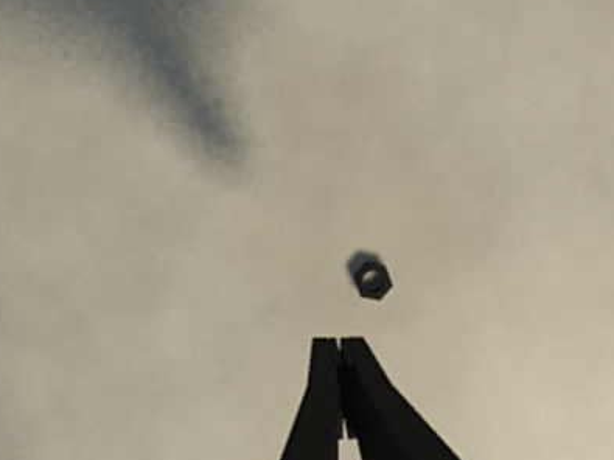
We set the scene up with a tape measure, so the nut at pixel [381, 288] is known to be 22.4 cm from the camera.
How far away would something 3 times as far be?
It works out to 67.2 cm.
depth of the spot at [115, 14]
The depth is 22.6 cm.
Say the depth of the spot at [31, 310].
The camera is 24.1 cm from the spot at [31, 310].
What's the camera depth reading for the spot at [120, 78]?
The camera is 22.9 cm from the spot at [120, 78].
